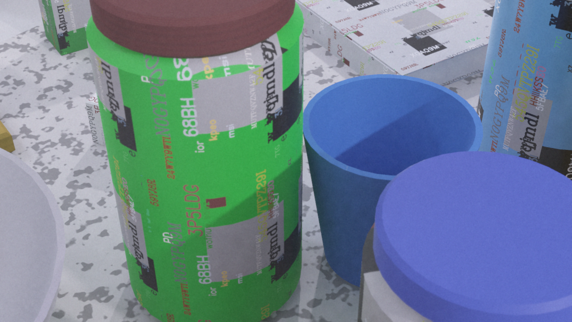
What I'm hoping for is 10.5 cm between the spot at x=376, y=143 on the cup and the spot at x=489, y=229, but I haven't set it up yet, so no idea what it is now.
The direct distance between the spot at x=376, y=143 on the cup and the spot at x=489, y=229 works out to 14.5 cm.
